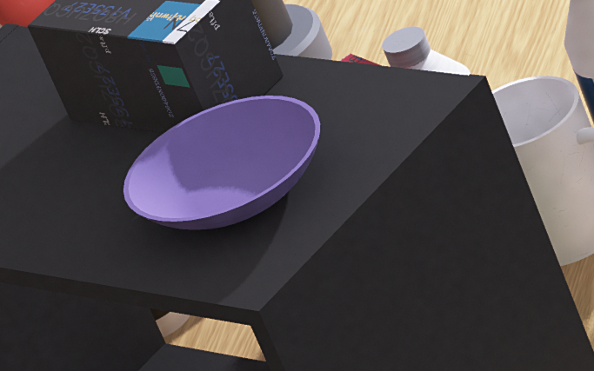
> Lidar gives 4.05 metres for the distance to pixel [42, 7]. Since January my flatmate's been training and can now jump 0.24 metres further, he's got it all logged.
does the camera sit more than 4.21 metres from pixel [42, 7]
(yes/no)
no
